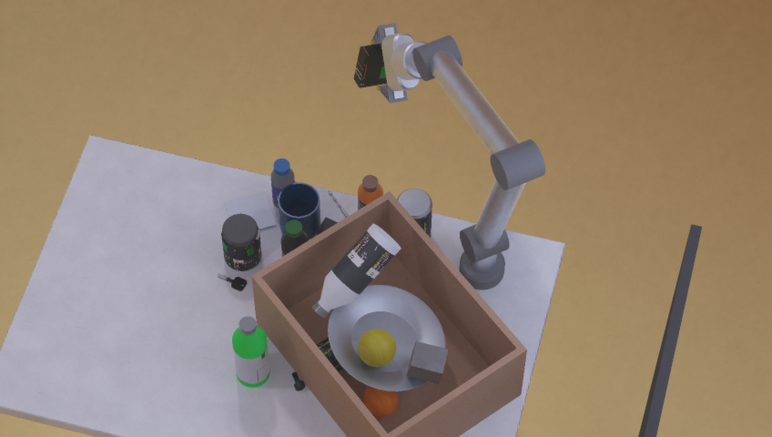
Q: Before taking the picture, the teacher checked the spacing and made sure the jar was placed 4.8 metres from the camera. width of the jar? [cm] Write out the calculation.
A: Depth ≈ 480.0 cm (from the question)
Endpoints: (222, 244), (259, 240)
Size in the image = sqrt((259 - 222)^2 + (244 - 240)^2) = 37 px
Focal length ≈ 2030 px
Physical size = depth * size in the image / focal length = 480.0 * 37 / 2030 = 8.7 cm
